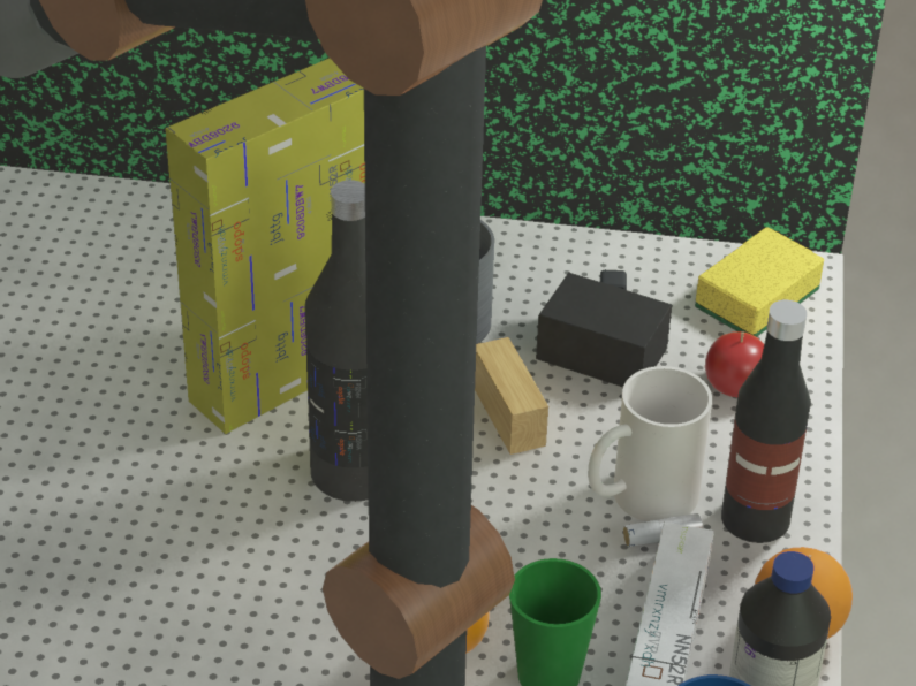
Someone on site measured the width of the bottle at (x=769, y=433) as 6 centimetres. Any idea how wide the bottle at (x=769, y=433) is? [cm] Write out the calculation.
True size = 6.0 cm (as stated)
There's nothing to calculate: the width is 6.0 cm.
